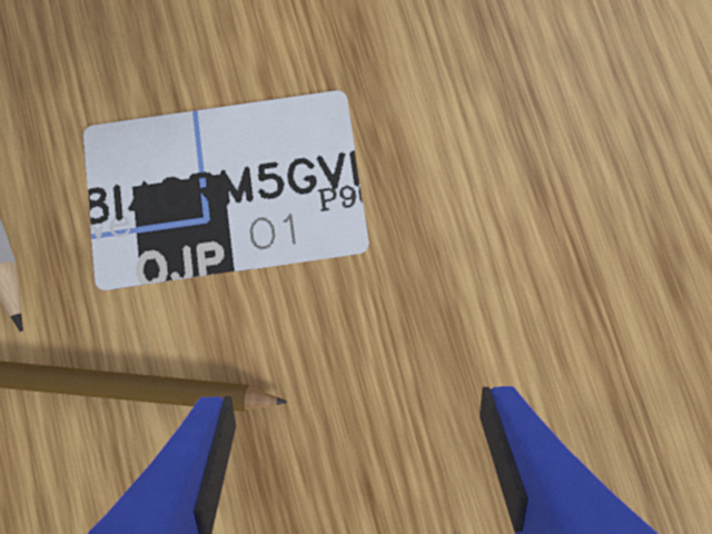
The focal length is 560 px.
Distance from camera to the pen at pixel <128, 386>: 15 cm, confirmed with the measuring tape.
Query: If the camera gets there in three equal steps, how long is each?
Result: 5 cm
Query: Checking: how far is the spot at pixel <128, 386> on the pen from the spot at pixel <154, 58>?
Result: 9.7 cm
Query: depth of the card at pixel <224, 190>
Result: 16.4 cm
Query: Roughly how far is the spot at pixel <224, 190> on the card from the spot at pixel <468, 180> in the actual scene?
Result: 7.1 cm
